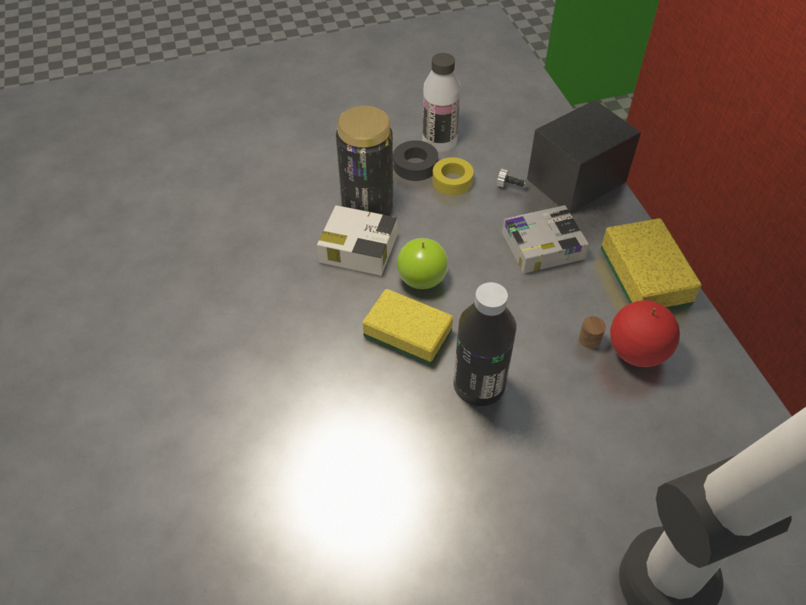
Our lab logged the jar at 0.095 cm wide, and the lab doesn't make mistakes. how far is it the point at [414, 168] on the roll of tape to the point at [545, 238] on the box 21 cm
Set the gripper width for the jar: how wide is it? That 0.095 cm doesn't fit this picture. I'd estimate 6.5 cm.
